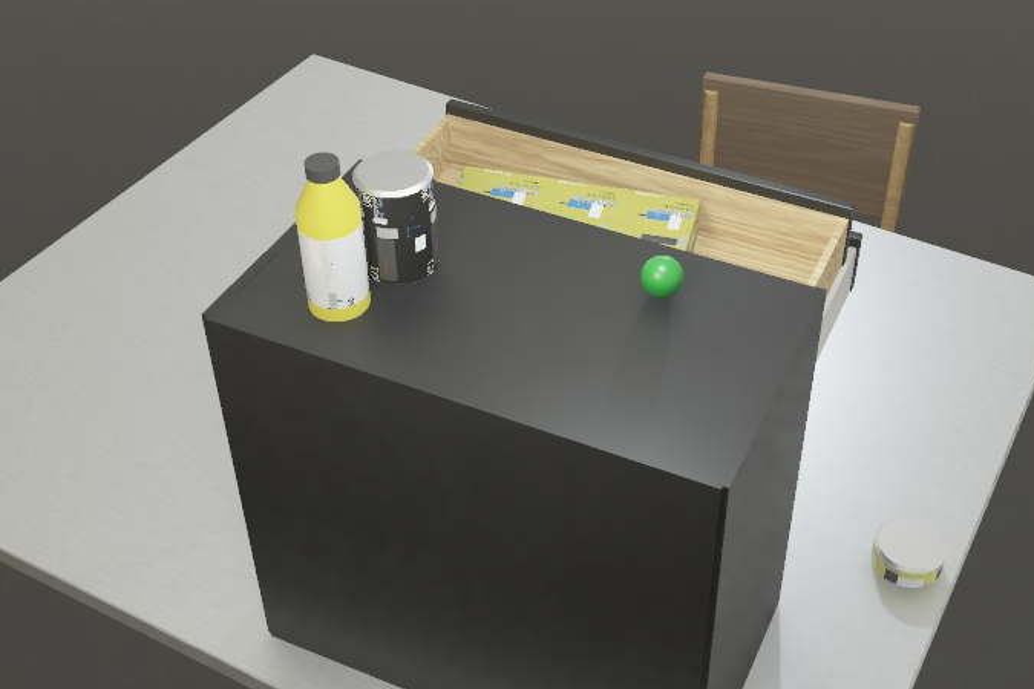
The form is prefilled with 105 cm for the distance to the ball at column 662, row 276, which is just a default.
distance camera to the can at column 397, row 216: 128 cm
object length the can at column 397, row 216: 12 cm
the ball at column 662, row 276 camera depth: 130 cm
